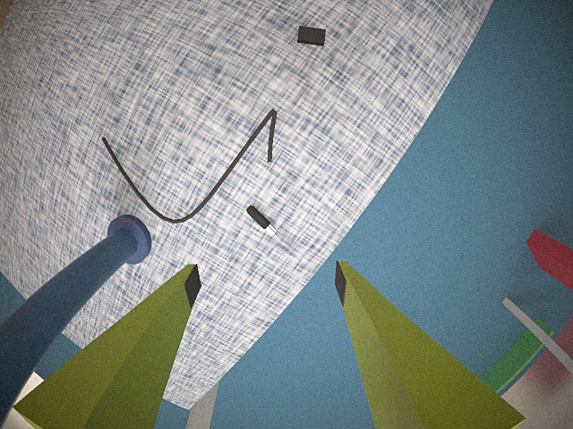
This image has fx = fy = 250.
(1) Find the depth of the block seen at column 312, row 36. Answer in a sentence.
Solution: Its depth is about 30 centimeters.
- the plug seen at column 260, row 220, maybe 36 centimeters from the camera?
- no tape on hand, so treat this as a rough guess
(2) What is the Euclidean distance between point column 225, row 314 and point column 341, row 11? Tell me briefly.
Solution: 56 centimeters or so.
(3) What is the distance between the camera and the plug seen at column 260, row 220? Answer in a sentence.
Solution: The camera is 38 centimeters from the plug seen at column 260, row 220.
